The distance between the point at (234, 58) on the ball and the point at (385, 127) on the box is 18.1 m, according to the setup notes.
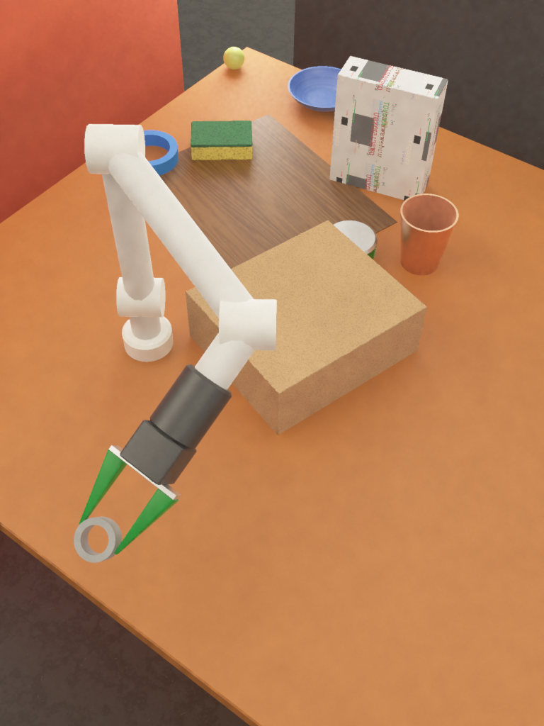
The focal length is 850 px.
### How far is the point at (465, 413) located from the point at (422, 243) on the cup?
10.8 inches

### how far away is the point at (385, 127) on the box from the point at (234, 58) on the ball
That 18.1 m doesn't fit this picture. I'd estimate 18.1 inches.

